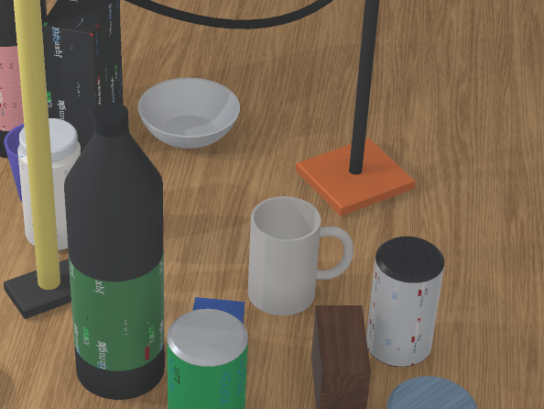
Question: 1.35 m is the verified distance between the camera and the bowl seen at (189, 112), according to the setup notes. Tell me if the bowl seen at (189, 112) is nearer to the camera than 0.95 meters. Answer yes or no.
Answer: No

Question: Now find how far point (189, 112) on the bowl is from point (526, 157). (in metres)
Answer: It comes to 0.31 meters.

